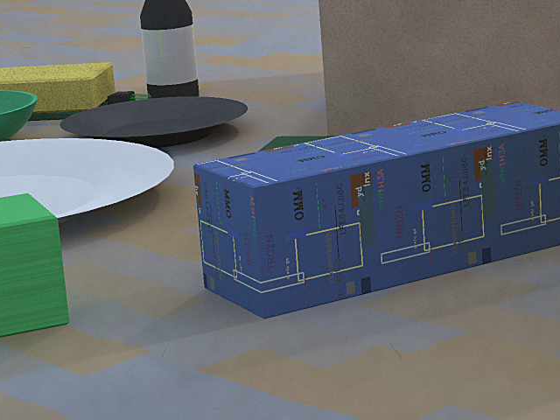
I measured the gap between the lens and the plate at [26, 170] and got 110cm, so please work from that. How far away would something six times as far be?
660cm

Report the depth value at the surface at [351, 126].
103.5cm

